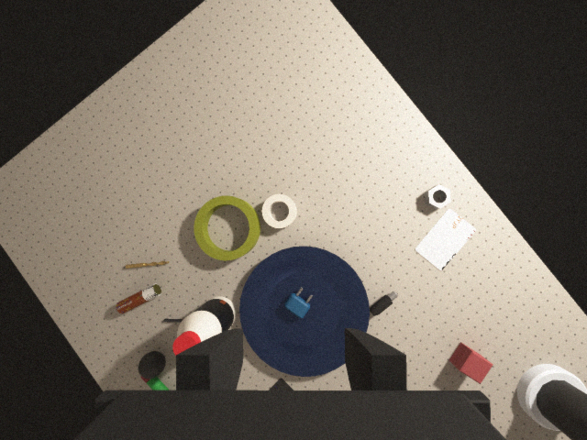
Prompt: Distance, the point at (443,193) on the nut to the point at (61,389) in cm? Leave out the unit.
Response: 189.6

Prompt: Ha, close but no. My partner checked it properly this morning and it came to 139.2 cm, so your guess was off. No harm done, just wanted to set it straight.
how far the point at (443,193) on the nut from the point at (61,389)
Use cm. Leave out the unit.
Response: 139.2

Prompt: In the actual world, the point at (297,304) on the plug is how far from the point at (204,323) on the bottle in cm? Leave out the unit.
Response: 10.3

